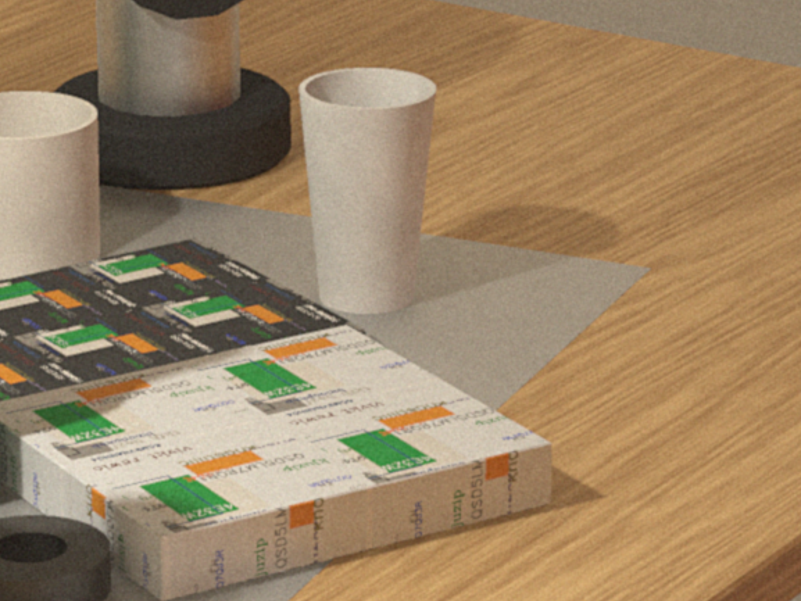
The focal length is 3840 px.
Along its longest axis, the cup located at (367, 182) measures 13 cm.
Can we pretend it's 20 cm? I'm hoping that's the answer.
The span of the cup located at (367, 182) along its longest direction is 13 cm.
